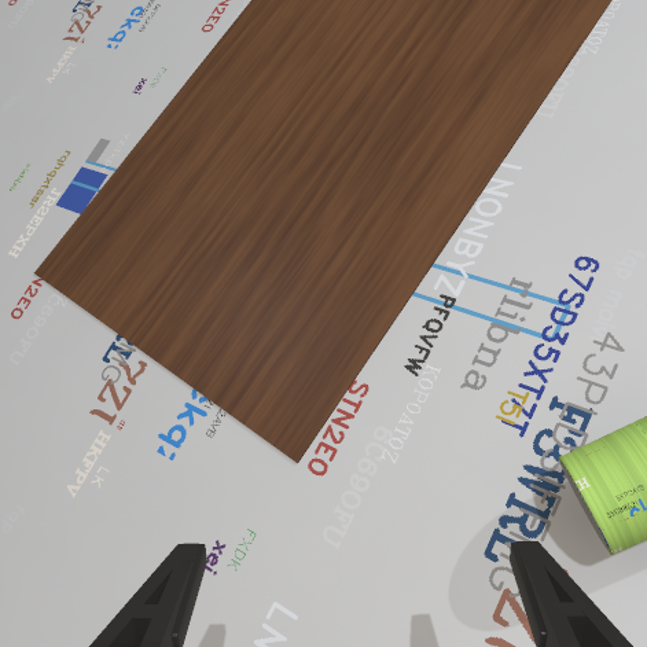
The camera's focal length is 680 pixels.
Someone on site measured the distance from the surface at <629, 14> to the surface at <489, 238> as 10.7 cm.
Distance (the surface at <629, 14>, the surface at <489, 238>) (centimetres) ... 10.7
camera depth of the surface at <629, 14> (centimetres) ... 25.7
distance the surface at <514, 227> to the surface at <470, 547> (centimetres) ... 11
